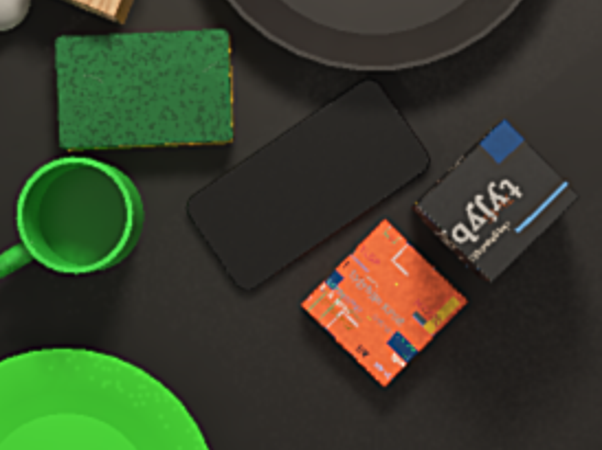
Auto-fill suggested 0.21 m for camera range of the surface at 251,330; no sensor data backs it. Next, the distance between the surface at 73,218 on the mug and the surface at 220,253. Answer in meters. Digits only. 0.1
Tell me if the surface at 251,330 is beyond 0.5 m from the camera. Yes
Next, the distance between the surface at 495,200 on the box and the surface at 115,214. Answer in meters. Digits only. 0.27
